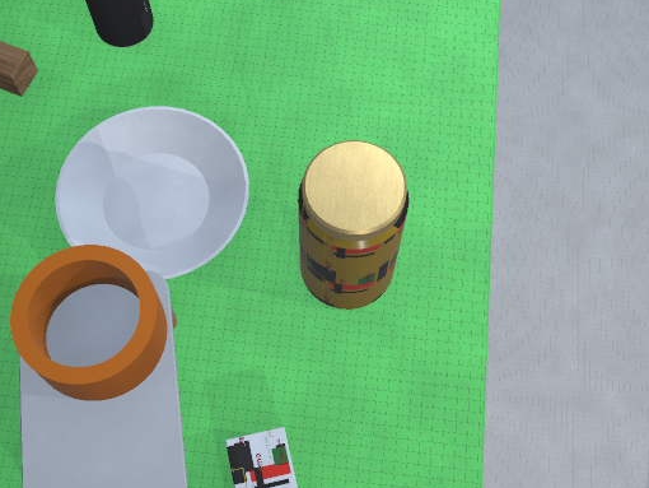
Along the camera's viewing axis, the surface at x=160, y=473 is 62.9 centimeters out.
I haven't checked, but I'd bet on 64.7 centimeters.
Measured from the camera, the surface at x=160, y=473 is 62.9 centimeters away.
